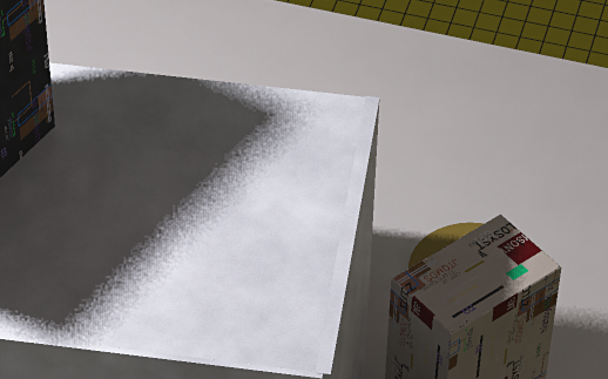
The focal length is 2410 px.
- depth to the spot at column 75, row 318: 1.47 m
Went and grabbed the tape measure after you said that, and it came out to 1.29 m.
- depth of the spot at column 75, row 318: 1.29 m
